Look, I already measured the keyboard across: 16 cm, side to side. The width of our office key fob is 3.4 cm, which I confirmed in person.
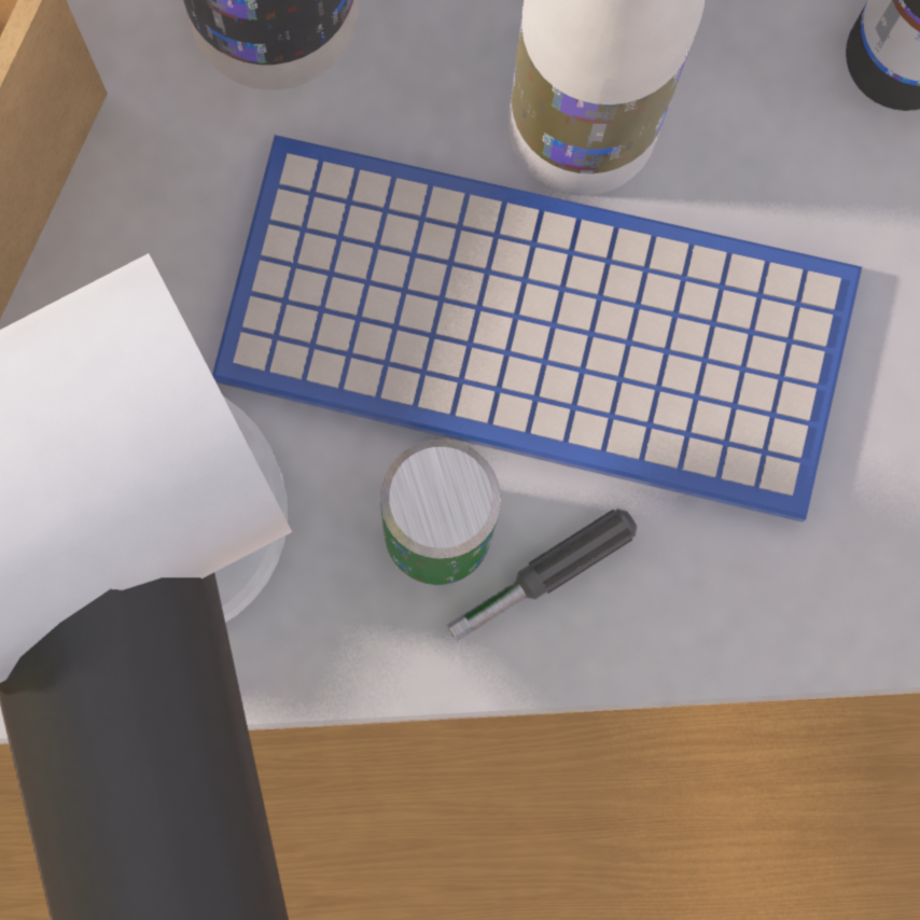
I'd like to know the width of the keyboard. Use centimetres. 16
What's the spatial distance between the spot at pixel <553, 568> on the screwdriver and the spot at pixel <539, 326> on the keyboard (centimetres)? 14.8
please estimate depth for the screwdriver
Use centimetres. 131.6
